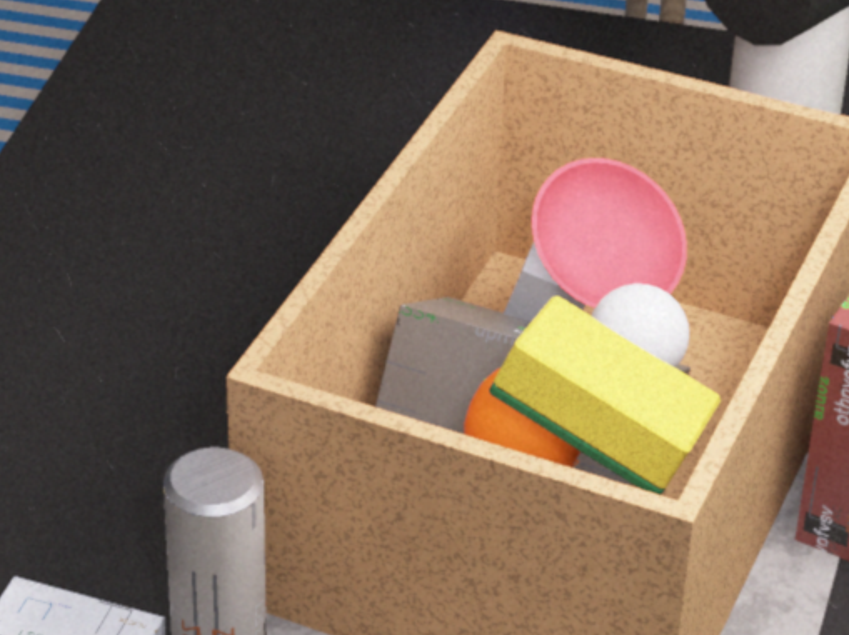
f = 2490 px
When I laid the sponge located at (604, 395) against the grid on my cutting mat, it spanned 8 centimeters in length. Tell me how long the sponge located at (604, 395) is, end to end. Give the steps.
Real span: about 8.0 cm (given)
So the length is 8.0 cm.
